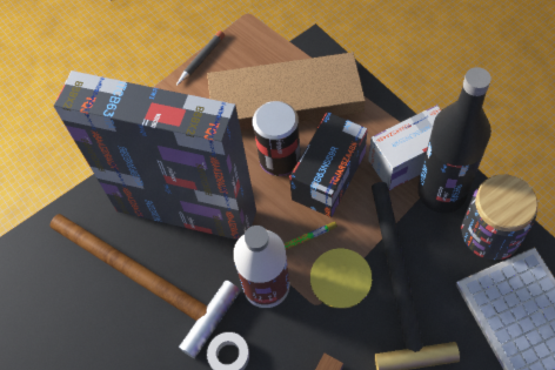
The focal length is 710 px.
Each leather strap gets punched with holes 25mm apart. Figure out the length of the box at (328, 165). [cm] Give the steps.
Distance from the camera ~ 106.9 cm
Edge pixels: (305, 206), (350, 121)
Apparent size = sqrt((350 - 305)**2 + (206 - 121)**2) = 96 px
True size = distance from the camera * apparent size / focal length = 106.9 * 96 / 710 = 14.5 cm
